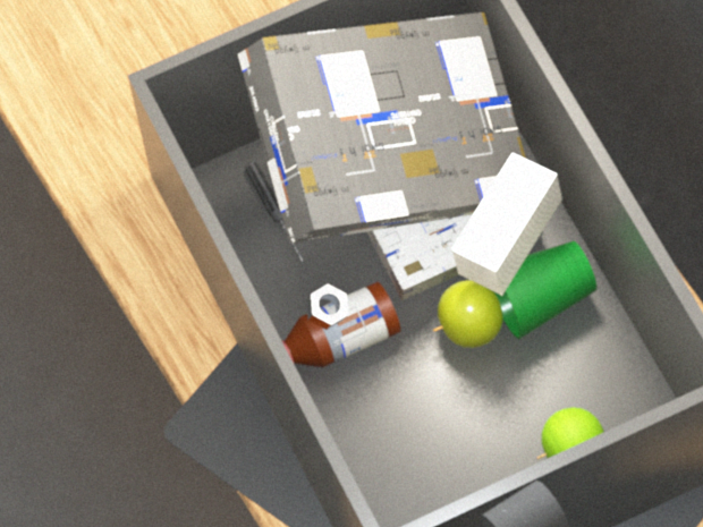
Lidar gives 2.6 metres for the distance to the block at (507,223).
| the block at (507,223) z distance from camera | 2.6 metres. |
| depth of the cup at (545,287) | 2.65 metres. |
